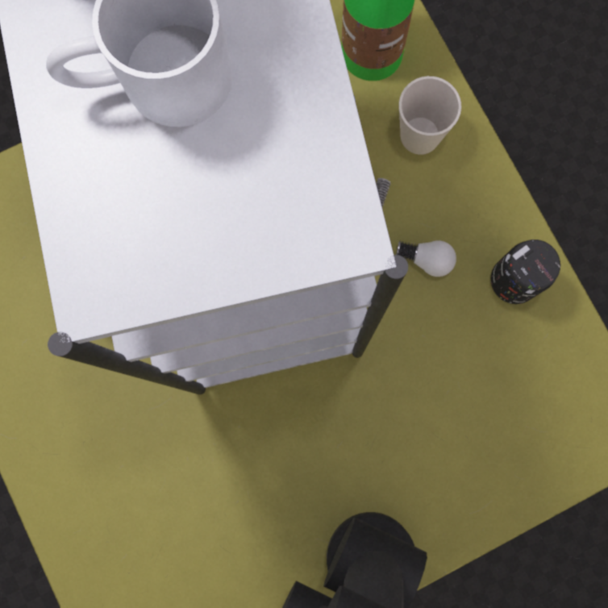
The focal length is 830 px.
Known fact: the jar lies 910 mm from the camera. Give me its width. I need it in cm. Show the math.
Depth ≈ 91.0 cm (your figure)
Edges: (507, 253), (544, 291)
Apparent span = √((544 - 507)² + (291 - 253)²) = 53 px
Physical span = depth · apparent span / focal length = 91.0 · 53 / 830 = 5.8 cm
